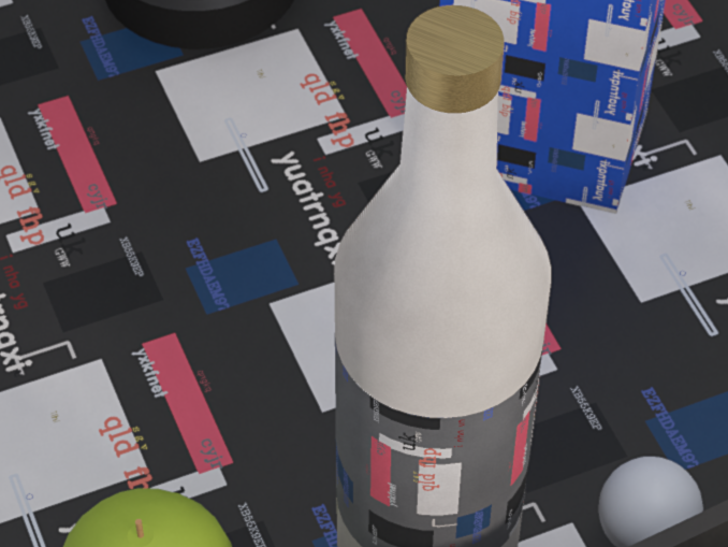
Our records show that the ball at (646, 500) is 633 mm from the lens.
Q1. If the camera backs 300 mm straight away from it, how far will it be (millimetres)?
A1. 933 mm

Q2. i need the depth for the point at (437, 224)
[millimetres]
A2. 513 mm

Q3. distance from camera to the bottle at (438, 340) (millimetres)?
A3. 529 mm

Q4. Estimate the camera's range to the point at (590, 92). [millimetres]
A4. 697 mm

